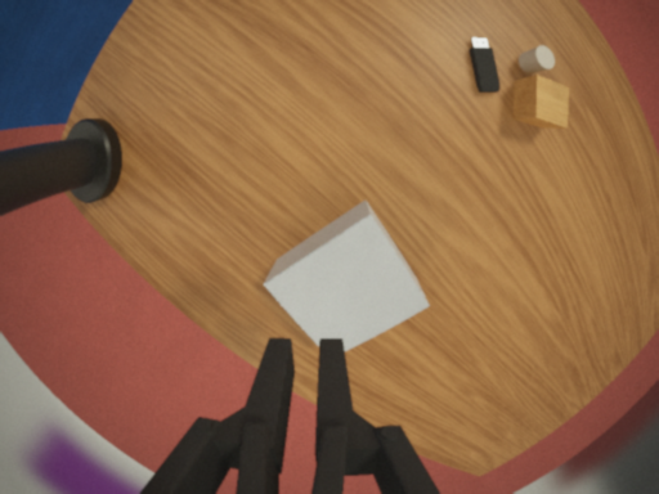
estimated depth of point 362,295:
207 millimetres
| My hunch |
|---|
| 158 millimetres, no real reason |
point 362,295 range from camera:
207 millimetres
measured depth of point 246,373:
1520 millimetres
